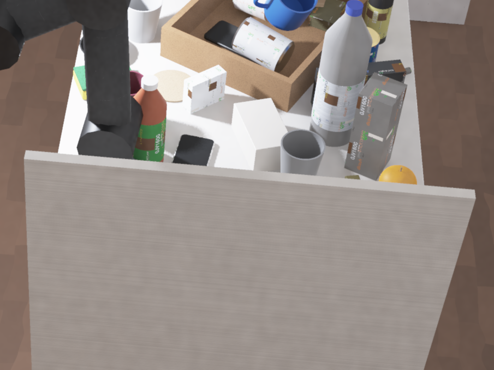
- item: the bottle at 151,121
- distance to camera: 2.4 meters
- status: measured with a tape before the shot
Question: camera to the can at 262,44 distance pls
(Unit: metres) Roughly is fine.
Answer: 2.7 meters

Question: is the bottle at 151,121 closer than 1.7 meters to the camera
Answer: No

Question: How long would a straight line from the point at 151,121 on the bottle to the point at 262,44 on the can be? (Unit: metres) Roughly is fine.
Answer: 0.4 meters

